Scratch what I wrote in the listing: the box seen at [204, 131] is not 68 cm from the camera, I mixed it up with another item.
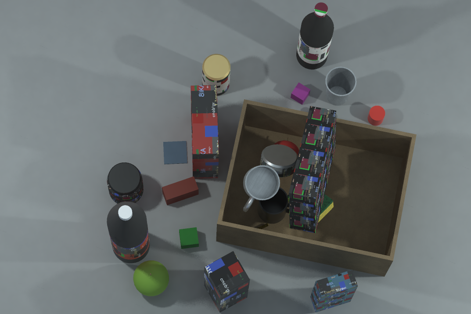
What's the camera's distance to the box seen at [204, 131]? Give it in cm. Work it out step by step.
Actual span: about 5.9 cm
Edge pixels: (191, 132), (217, 131)
Span in the image = sqrt((217 - 191)^2 + (132 - 131)^2) = 26 px
Focal length: about 1570 px
Depth = focal length * actual span / span in the image = 1570 * 5.9 / 26 = 356.3 cm
